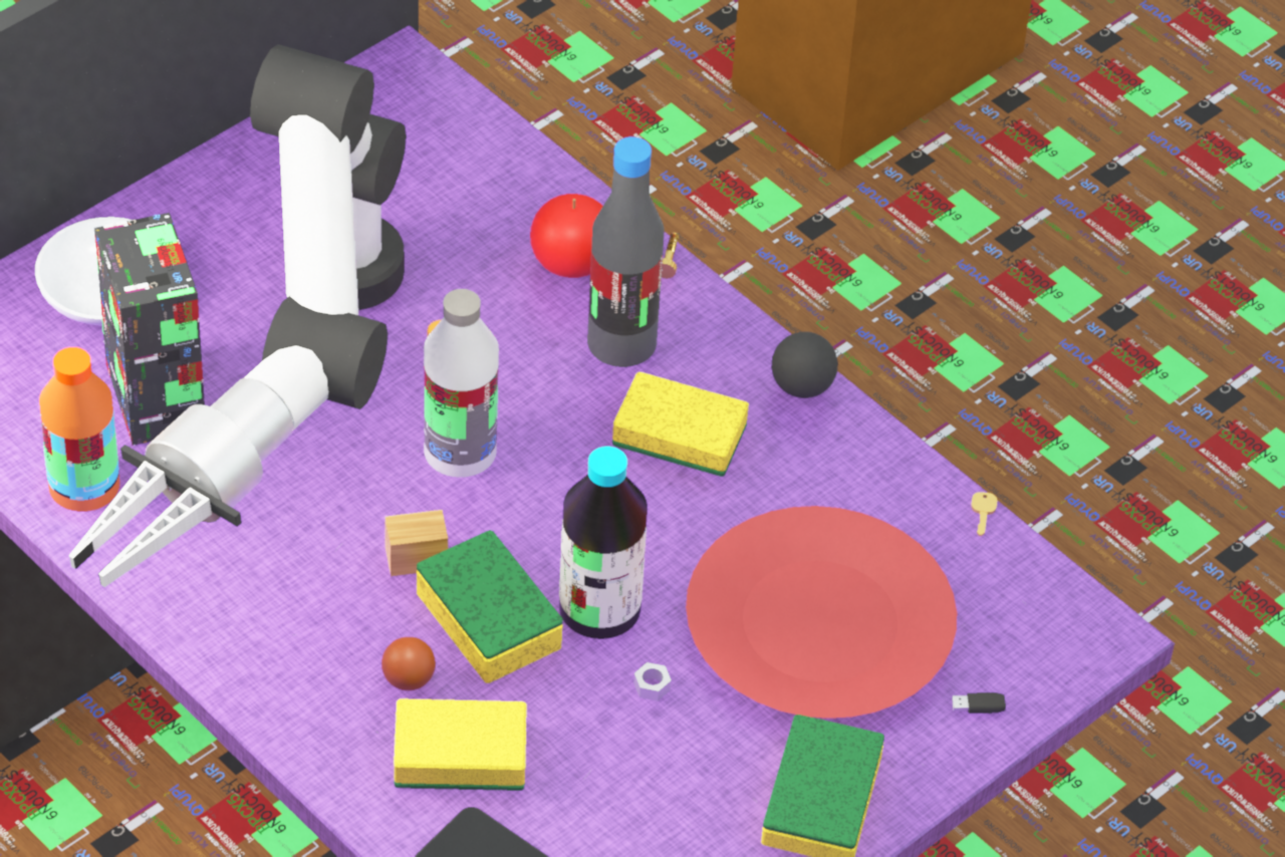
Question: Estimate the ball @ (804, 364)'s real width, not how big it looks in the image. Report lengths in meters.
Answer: 0.05 m

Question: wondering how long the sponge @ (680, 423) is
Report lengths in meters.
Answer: 0.1 m

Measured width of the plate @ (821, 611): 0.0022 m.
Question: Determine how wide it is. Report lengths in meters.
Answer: That 0.0022 m doesn't fit this picture. I'd estimate 0.22 m.

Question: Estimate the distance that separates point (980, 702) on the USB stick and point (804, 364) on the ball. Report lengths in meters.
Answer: 0.35 m

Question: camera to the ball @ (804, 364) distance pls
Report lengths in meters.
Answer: 3.3 m

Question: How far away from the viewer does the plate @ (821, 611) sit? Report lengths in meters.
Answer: 3.18 m

